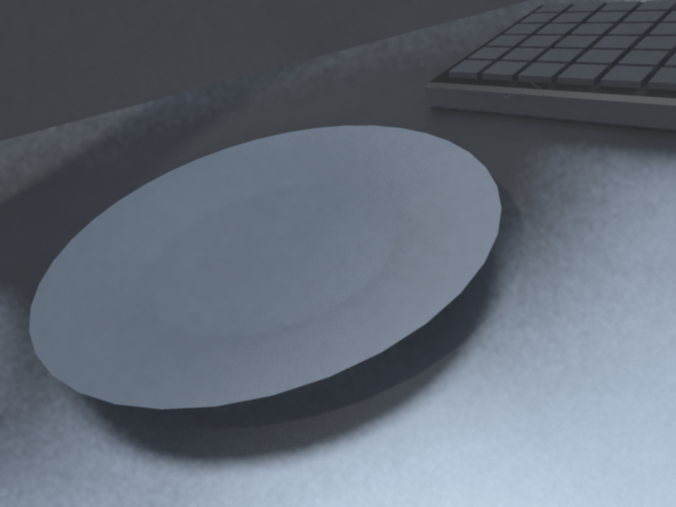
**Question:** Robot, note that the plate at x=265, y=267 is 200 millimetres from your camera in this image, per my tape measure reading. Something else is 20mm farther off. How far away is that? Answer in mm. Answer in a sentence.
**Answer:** That would be 220mm.

